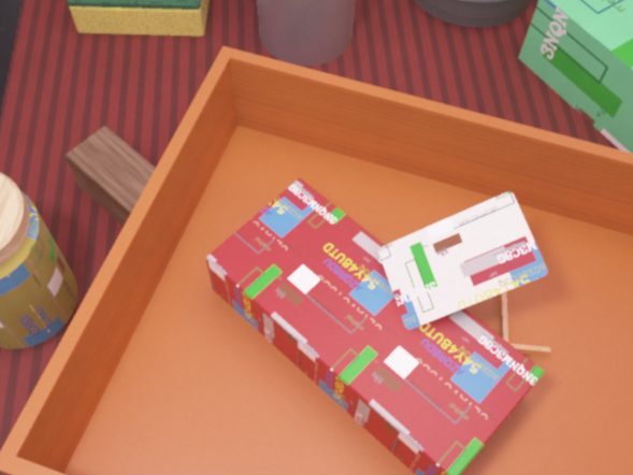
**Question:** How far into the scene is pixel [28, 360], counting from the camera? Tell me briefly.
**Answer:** That's 0.468 metres.

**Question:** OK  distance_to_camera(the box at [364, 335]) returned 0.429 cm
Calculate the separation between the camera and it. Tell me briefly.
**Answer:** 0.429 cm can't be right. It looks like about 0.429 metres.

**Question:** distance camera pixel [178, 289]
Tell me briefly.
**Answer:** 0.492 metres from the camera.

